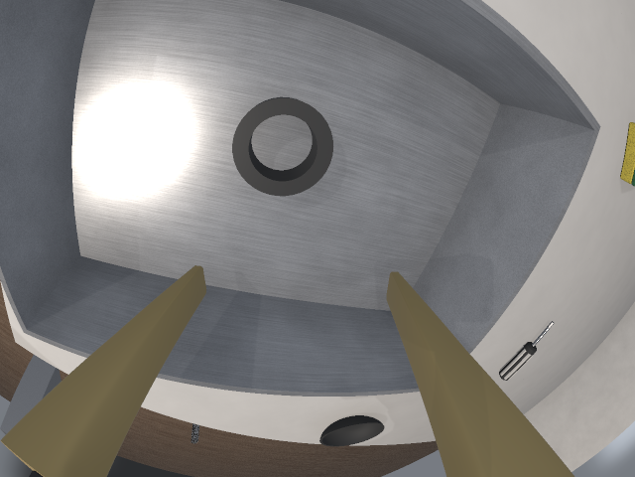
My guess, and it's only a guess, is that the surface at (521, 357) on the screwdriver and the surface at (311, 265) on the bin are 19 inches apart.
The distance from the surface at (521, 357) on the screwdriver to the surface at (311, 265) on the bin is 14.8 inches.
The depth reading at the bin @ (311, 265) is 7.2 inches.
